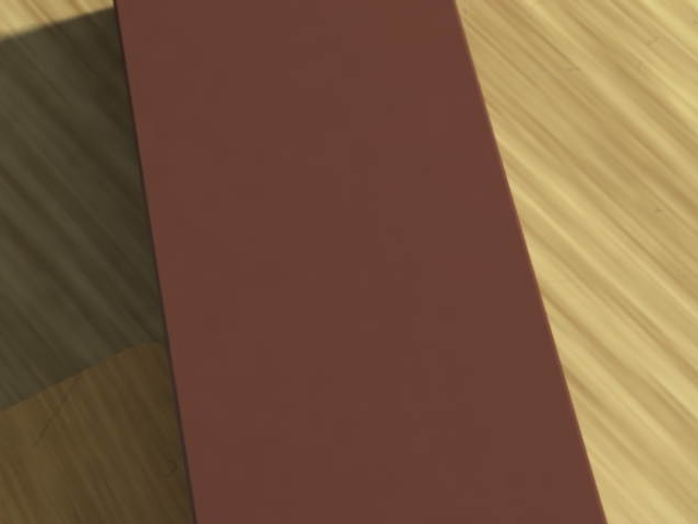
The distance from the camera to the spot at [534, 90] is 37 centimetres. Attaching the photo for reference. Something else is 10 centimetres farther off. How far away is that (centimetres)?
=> 47 centimetres
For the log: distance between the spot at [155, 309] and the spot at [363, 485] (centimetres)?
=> 7.5 centimetres
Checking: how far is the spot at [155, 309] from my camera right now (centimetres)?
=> 34.1 centimetres
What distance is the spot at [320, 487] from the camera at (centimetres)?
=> 28.7 centimetres
